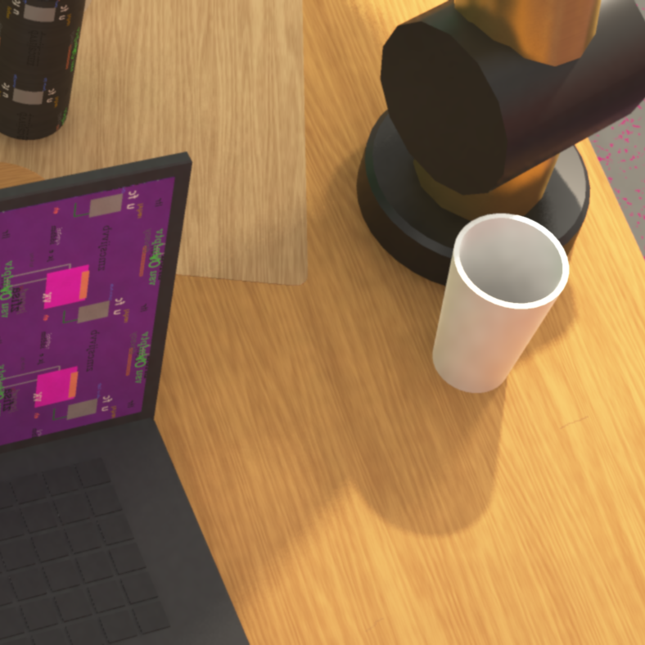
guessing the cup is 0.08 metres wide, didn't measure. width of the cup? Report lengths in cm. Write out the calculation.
Distance from the camera ≈ 143.9 cm
Edges: (444, 294), (546, 314)
Size in pixels = √((546 - 444)² + (314 - 294)²) = 104 px
Focal length ≈ 2530 px
Actual size = distance from the camera × size in pixels / focal length = 143.9 × 104 / 2530 = 5.9 cm
